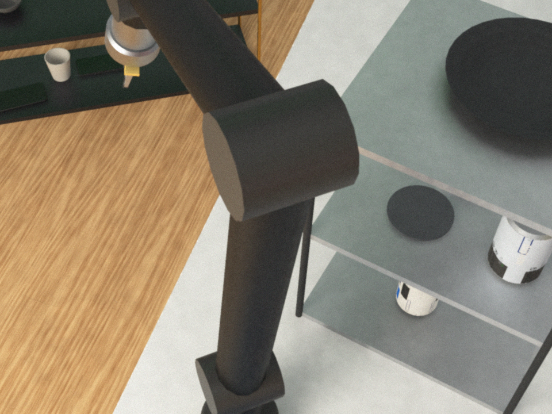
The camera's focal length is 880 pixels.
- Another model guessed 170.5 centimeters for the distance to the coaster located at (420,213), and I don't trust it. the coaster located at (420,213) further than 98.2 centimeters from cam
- yes
